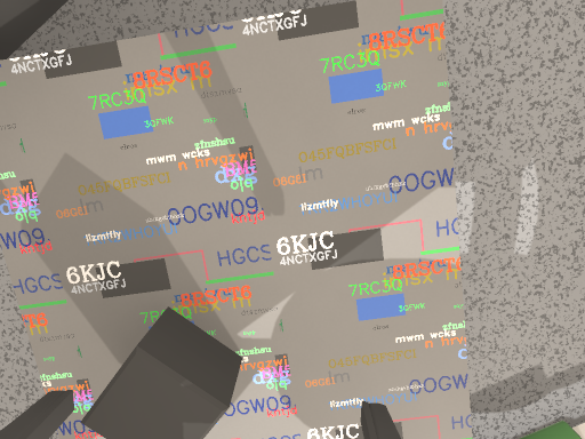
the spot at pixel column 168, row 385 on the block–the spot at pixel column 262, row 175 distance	65 millimetres
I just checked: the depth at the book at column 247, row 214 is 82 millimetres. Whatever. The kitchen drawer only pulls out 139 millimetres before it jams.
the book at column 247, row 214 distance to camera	82 millimetres
